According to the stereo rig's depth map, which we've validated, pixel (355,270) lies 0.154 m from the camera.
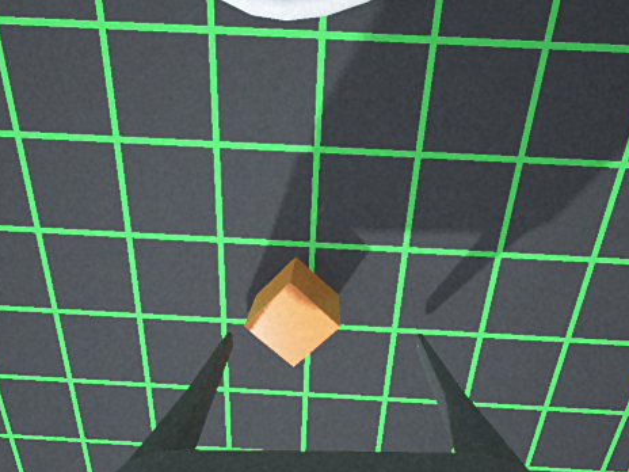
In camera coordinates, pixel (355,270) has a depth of 0.154 m.
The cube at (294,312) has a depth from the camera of 0.132 m.
